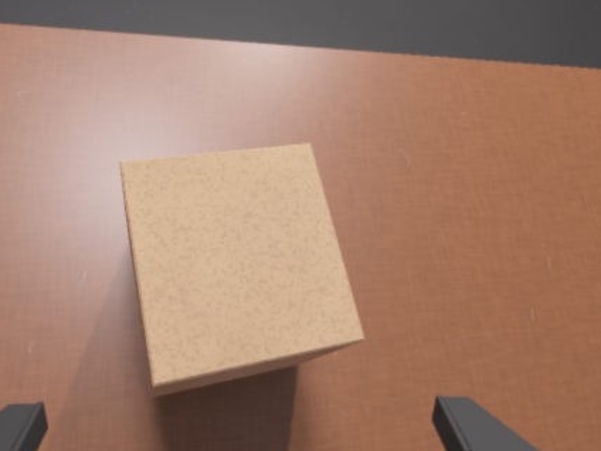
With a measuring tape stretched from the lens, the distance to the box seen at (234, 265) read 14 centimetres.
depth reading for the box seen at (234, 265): 14 centimetres
